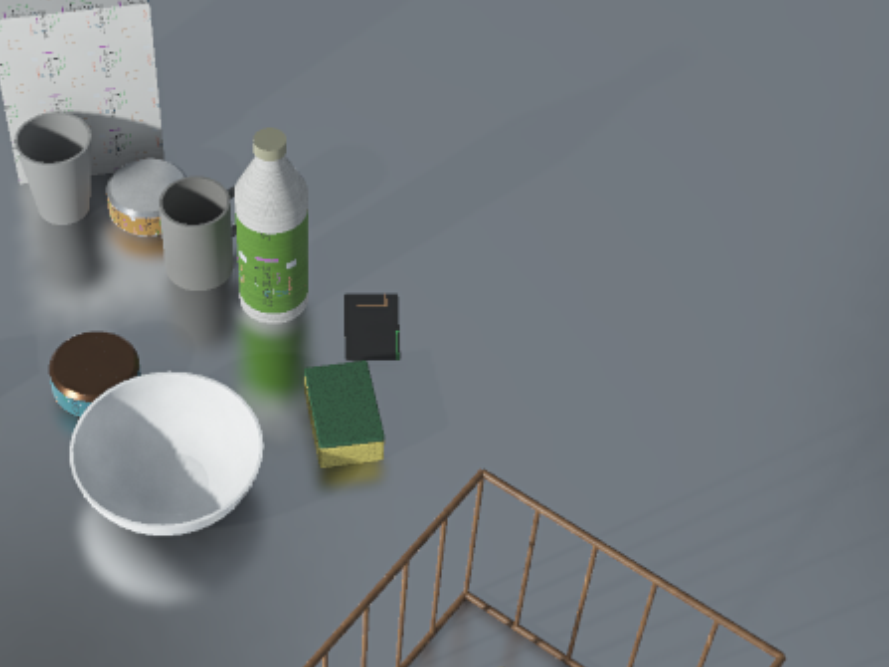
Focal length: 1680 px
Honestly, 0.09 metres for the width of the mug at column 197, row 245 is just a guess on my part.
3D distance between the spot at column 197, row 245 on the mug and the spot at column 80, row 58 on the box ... 0.22 metres.
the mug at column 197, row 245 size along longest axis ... 0.11 metres.
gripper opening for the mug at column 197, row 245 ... 0.07 metres.
